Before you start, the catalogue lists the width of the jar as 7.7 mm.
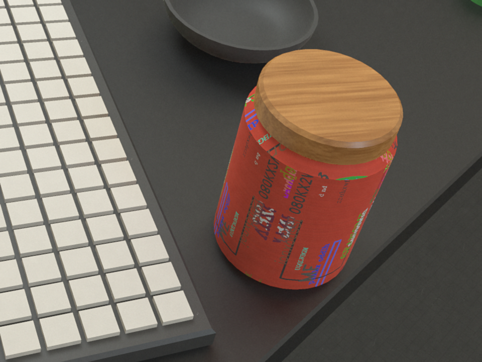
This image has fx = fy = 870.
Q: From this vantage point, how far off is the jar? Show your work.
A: 7.7 mm can't be right, so I'll go by the picture.
True size ≈ 7.7 cm
Edge pixels: (236, 138), (374, 200)
Size in the image = √((374 - 236)² + (200 - 138)²) = 151 px
Depth = focal length · true size / size in the image = 870 · 7.7 / 151 = 44.4 cm
